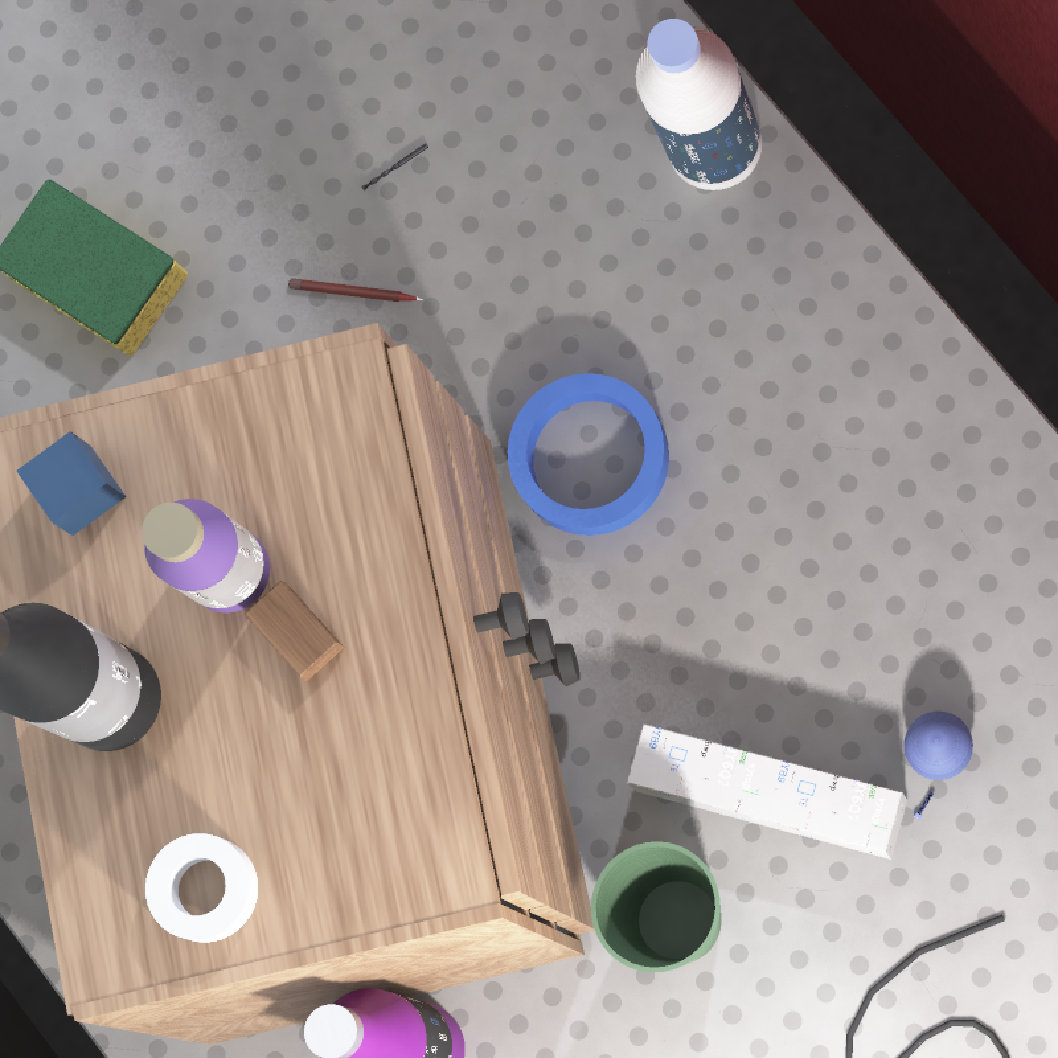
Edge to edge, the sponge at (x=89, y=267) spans 0.07 m.
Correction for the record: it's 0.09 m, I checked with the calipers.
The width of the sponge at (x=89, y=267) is 0.09 m.
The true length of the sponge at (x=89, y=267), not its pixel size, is 0.15 m.
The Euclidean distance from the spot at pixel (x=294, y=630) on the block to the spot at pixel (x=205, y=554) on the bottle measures 0.12 m.
